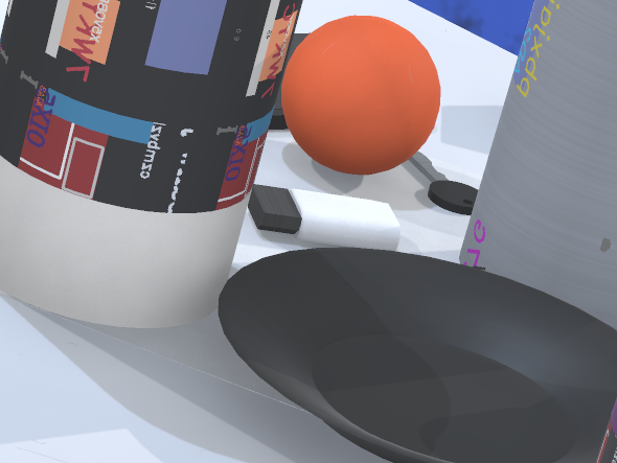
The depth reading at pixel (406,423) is 103.5 cm.
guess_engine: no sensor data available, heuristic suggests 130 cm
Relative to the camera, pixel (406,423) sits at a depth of 103.5 cm.
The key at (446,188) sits 122.1 cm from the camera.
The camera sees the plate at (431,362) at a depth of 108.1 cm.
